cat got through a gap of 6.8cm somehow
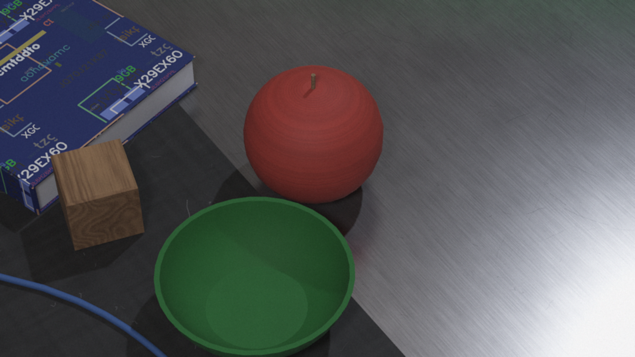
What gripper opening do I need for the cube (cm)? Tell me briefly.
The physical width of the cube comes out to 4.4cm.

